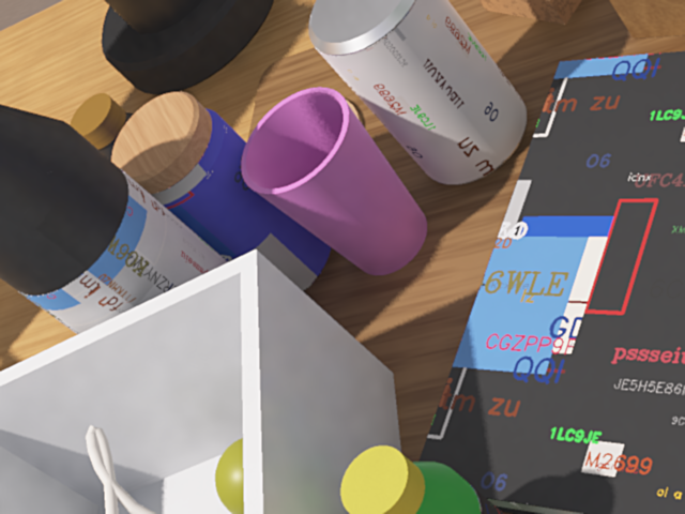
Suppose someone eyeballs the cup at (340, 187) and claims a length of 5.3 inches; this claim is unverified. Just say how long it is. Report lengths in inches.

4.2

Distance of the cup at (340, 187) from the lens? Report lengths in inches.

26.2

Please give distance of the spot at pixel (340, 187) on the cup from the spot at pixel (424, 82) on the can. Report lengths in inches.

2.6

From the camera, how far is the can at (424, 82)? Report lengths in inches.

26.3

